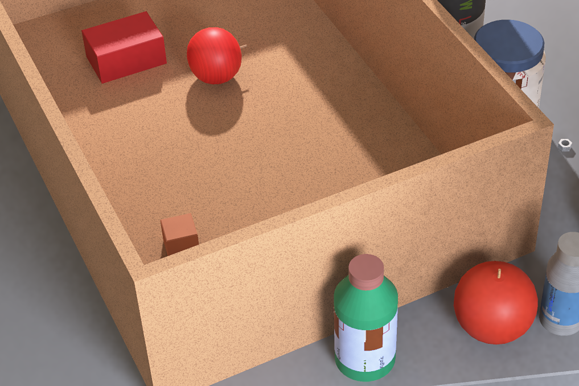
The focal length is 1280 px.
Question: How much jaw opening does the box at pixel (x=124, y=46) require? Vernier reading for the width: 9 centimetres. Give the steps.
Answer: Actual span = 9.0 cm (your figure)
There's nothing to calculate: the width is 9.0 cm.
